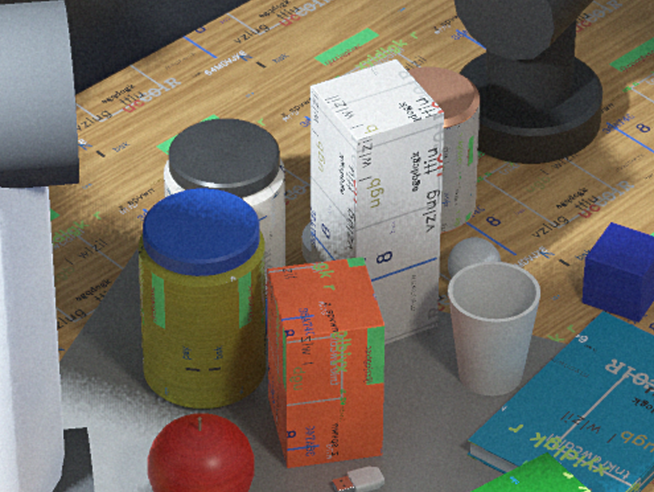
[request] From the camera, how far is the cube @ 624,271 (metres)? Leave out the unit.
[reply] 2.5
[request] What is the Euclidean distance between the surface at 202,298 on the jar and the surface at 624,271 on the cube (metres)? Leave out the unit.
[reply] 0.33
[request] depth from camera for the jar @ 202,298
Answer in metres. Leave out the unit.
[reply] 2.38
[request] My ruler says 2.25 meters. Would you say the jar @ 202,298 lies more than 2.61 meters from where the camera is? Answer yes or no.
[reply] no
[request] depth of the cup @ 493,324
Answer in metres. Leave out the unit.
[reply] 2.28
